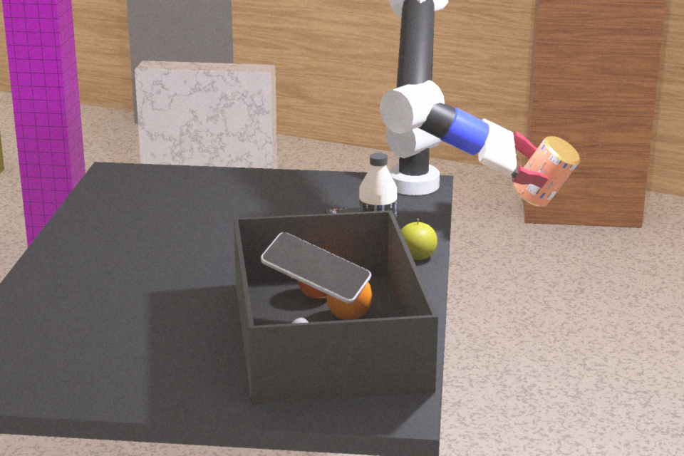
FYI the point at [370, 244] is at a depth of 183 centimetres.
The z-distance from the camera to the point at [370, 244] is 183 centimetres.
